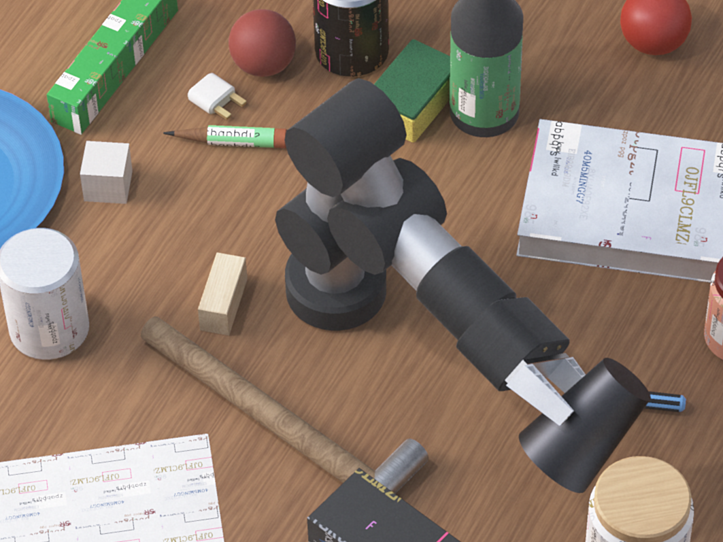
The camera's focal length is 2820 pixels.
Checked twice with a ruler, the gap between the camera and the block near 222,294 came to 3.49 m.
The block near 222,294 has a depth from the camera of 3.49 m.
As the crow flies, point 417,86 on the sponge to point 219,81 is 0.27 m.
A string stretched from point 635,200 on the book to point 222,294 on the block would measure 0.54 m.
